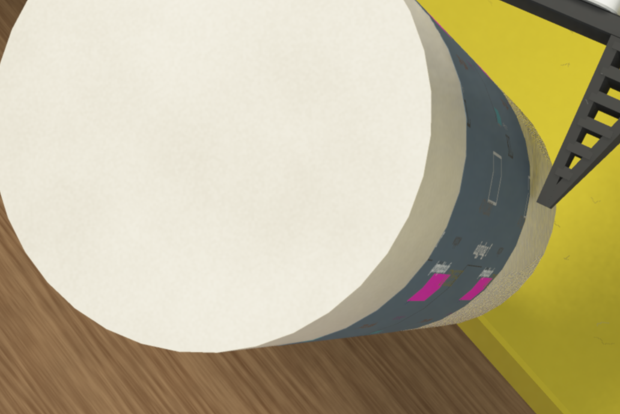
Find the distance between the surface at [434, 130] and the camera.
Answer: about 258 millimeters
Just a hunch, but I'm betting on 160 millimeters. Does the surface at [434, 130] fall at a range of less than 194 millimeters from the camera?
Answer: no
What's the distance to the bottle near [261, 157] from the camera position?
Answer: about 263 millimeters
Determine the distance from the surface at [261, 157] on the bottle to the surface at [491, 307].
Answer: about 223 millimeters
